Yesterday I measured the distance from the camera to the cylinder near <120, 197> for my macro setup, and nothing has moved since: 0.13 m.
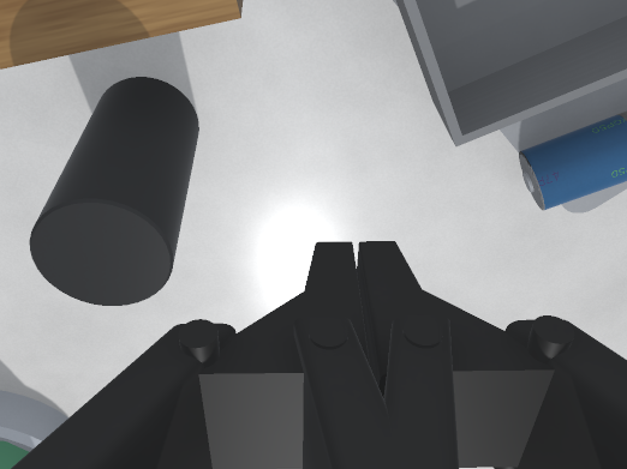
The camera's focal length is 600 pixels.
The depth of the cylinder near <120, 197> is 0.13 m.
